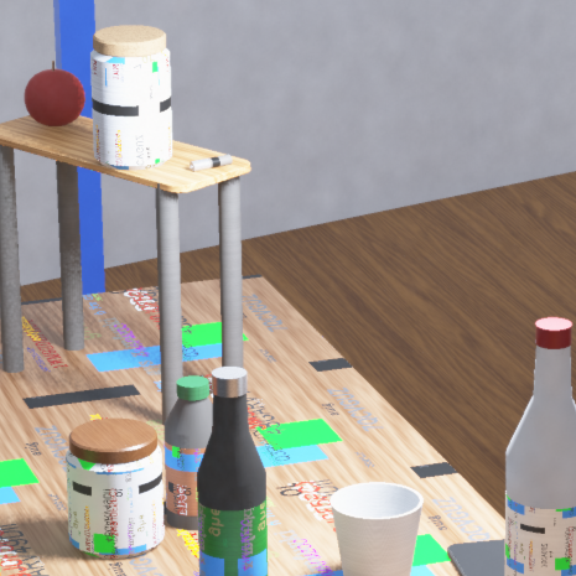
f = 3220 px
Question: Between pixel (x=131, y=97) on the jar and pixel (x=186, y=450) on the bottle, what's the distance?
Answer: Roughly 39 cm in a straight line.

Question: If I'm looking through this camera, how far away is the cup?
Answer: About 286 cm.

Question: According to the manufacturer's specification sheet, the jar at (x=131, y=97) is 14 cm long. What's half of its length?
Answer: Going by the figure you gave, it's 7 cm.

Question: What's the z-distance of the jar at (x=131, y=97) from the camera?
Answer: The camera is 314 cm from the jar at (x=131, y=97).

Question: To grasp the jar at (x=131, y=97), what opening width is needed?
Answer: 8 cm

